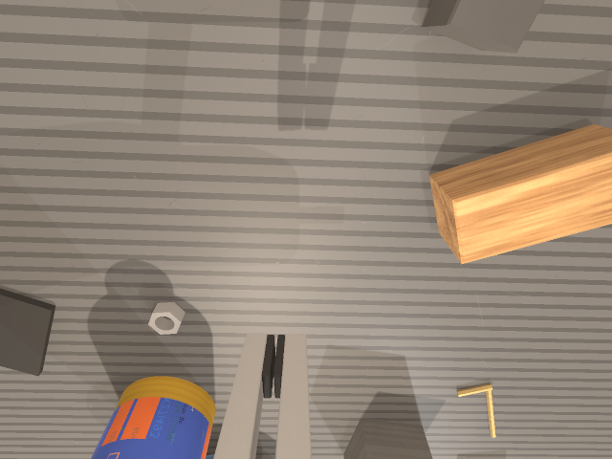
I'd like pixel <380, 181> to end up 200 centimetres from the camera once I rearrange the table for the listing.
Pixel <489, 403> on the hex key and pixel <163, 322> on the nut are 22.2 centimetres apart.
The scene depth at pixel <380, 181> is 16.5 centimetres.
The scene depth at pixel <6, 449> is 26.4 centimetres.
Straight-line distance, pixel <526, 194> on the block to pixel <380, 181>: 5.9 centimetres.
